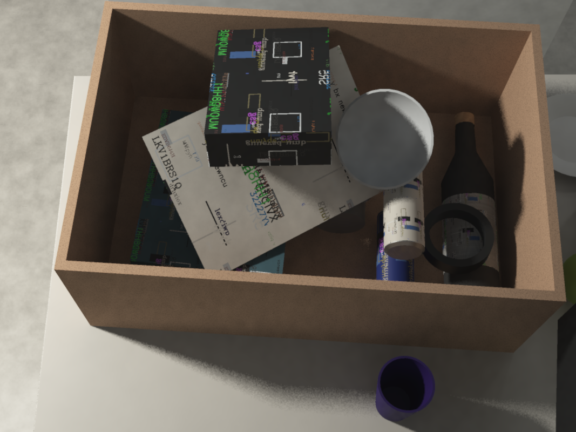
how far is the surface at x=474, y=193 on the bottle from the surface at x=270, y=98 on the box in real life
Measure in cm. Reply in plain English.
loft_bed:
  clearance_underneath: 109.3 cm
34.3 cm or so.

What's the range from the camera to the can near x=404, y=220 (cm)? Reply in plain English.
105.6 cm, roughly.

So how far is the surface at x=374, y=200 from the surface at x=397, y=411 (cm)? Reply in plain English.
approx 35.5 cm

